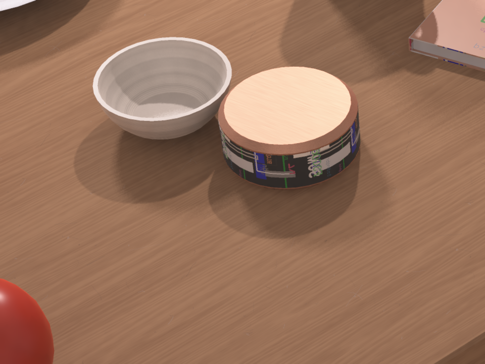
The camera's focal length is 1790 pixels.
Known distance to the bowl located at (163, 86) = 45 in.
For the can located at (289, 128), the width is 3 in.
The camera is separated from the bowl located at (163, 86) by 45 in.
